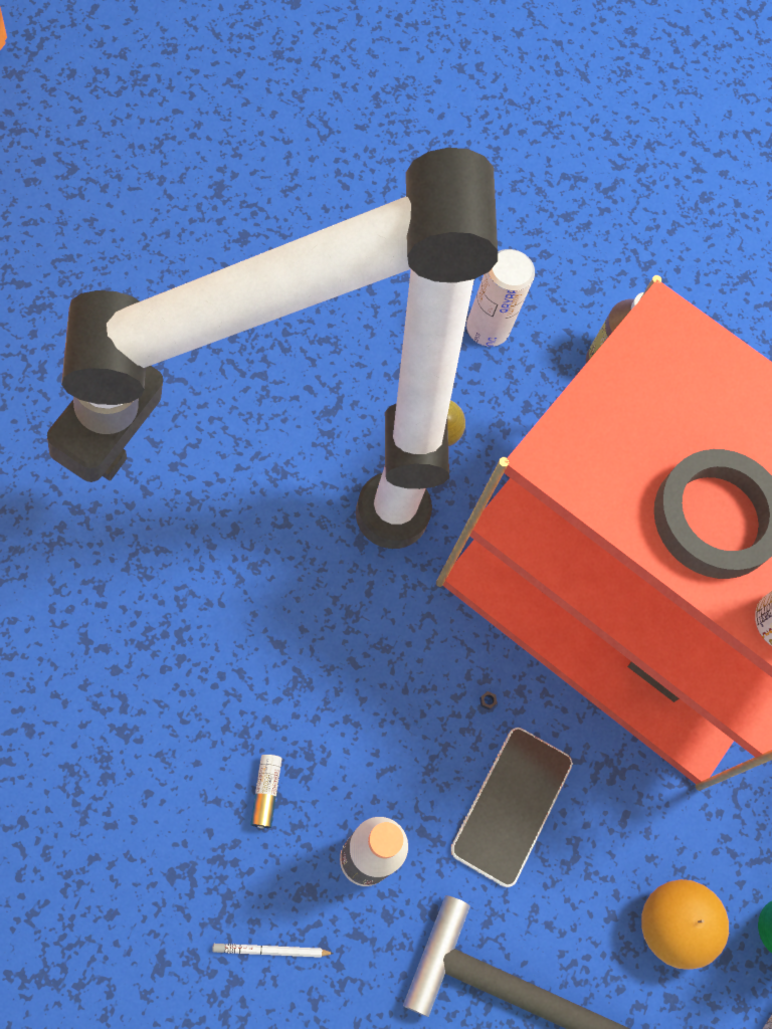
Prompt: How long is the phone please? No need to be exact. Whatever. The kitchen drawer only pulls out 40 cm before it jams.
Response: about 15 cm

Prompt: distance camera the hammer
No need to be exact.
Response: about 119 cm

